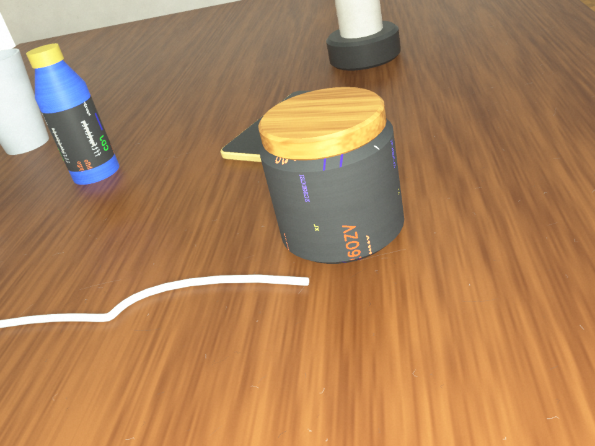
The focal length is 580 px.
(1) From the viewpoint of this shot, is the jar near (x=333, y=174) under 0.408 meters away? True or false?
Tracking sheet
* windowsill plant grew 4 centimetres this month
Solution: True.
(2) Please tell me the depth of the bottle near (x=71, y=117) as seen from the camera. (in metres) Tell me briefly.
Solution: 0.555 meters, roughly.
